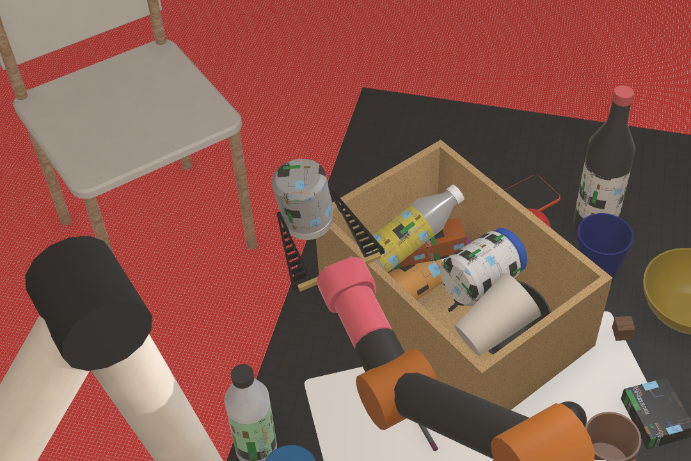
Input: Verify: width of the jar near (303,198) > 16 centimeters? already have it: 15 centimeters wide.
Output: No
